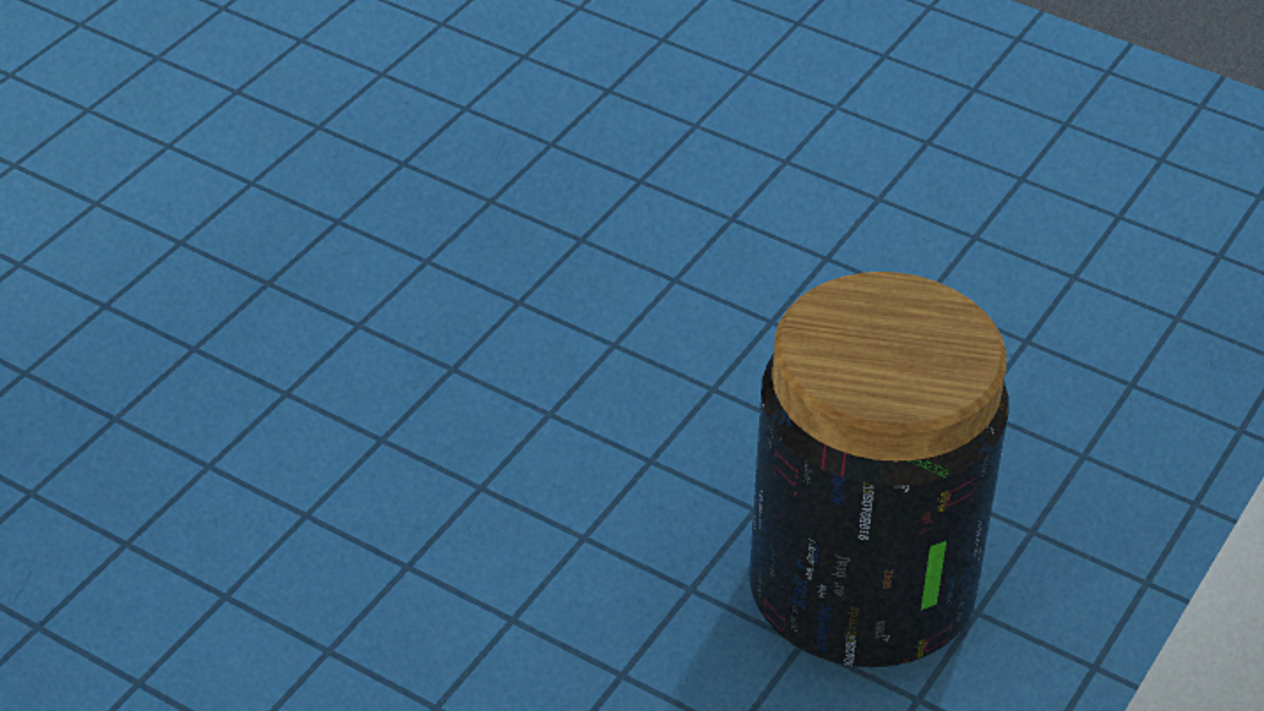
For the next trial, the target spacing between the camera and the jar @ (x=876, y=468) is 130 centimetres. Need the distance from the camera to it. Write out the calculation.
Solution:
Physical span ≈ 12.0 cm
Edge pixels: (839, 662), (906, 274)
Span in the image = √((906 - 839)² + (662 - 274)²) = 394 px
Focal length ≈ 2290 px
Depth = focal length × physical span / span in the image = 2290 × 12.0 / 394 = 69.7 cm
